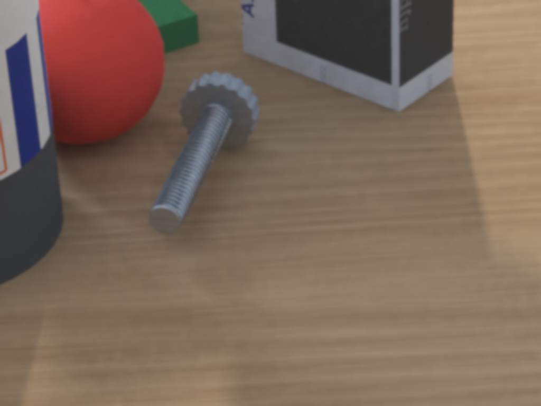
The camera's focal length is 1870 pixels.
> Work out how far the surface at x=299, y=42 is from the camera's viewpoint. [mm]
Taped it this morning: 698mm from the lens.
The answer is 698mm.
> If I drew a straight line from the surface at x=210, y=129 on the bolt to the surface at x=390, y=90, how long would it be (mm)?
I get 75mm.
